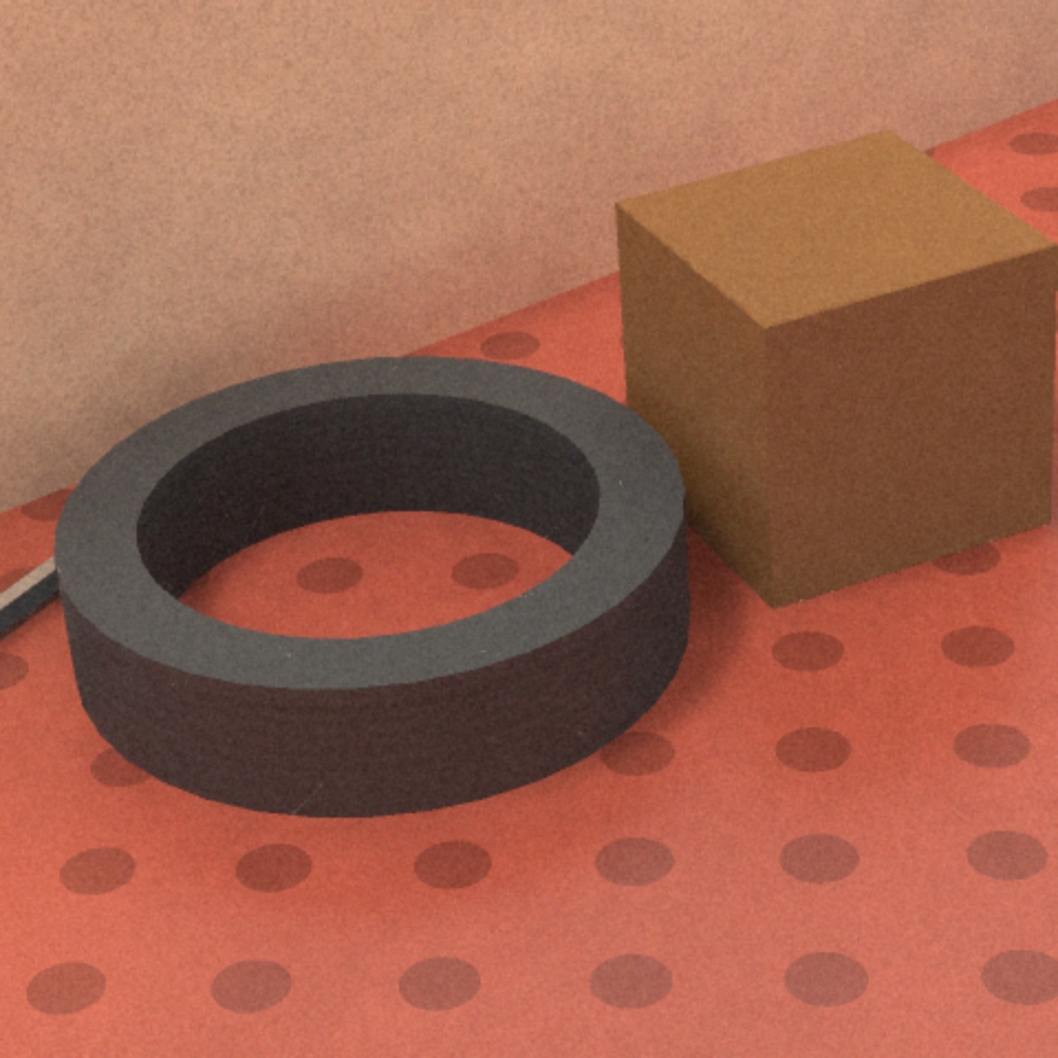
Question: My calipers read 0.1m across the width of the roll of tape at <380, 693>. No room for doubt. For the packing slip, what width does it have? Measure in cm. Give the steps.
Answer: Actual size: about 10.0 cm (given)
So the width is 10.0 cm.
